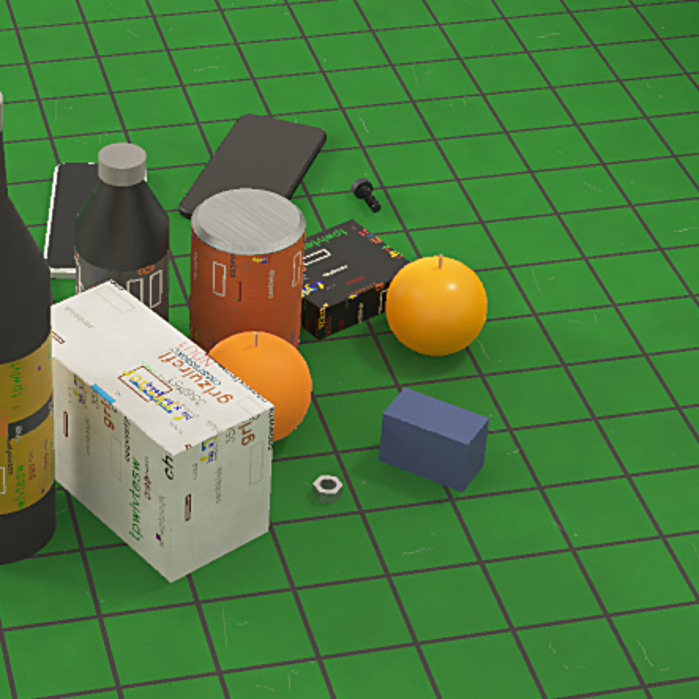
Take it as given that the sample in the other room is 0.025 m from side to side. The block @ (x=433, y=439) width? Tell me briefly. Maybe 0.07 m.
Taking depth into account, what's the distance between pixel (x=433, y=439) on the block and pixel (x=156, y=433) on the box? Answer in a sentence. It's about 0.2 m.
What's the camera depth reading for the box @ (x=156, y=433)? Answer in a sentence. I'd say 1.29 m.
